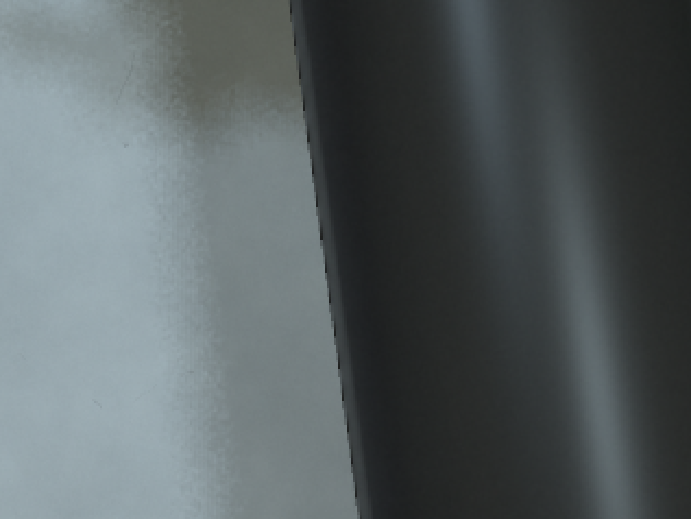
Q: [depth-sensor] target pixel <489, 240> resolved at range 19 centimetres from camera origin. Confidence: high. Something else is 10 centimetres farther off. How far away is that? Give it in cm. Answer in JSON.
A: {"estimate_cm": 29}
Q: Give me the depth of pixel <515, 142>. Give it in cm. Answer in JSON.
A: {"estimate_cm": 19.1}
